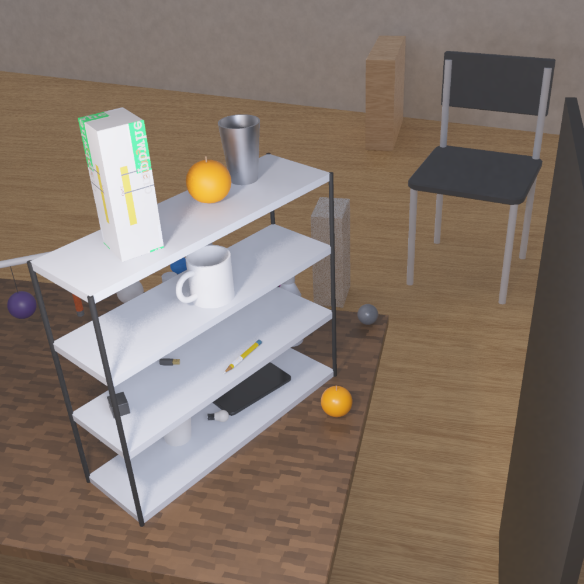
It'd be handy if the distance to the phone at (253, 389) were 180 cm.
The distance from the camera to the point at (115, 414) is 110 cm.
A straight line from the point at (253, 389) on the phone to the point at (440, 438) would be 105 cm long.
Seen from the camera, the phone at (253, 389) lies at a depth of 148 cm.
